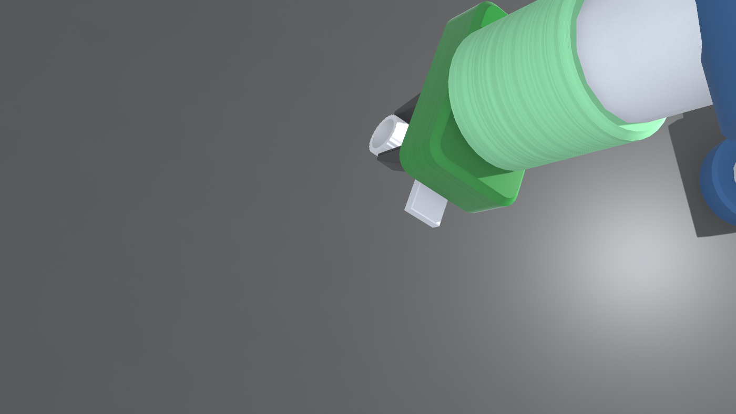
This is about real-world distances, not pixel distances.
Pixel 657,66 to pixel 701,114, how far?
596 millimeters
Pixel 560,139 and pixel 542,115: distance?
13 millimeters
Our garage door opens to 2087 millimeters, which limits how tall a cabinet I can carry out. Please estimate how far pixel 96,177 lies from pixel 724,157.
611 millimeters
